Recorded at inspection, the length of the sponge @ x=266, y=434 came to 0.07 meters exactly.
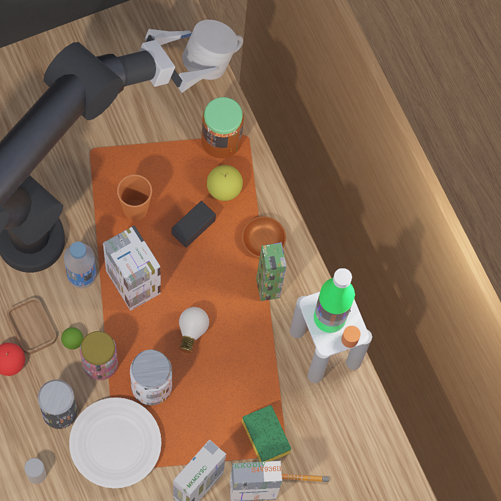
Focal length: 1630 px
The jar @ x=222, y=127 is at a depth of 2.27 meters.
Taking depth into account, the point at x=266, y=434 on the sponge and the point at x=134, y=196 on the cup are 0.39 meters apart.
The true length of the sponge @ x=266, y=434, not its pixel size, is 0.07 meters.
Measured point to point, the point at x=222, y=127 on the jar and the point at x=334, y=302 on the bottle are 0.36 meters apart.
